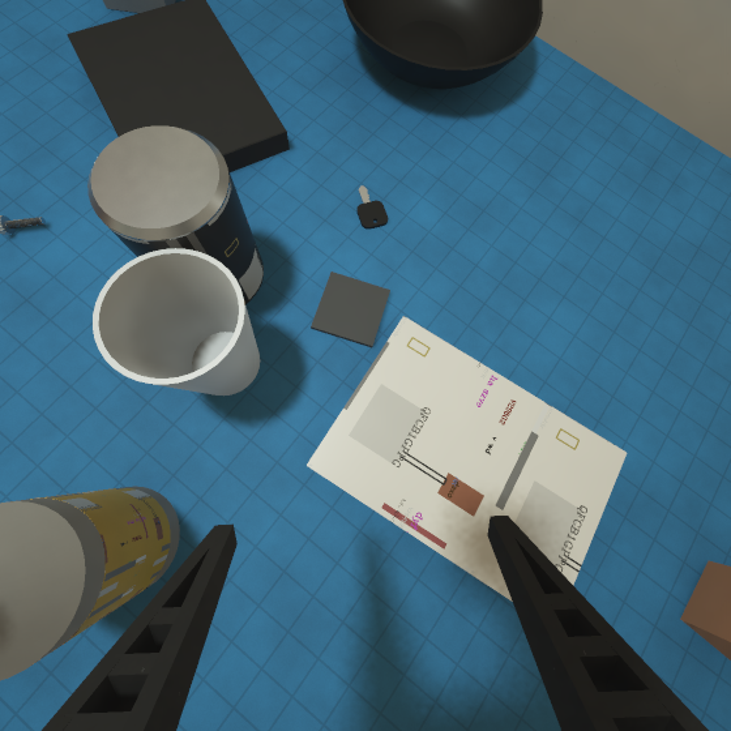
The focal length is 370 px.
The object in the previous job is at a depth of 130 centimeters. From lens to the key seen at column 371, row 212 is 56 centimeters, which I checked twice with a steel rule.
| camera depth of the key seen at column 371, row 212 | 56 centimeters |
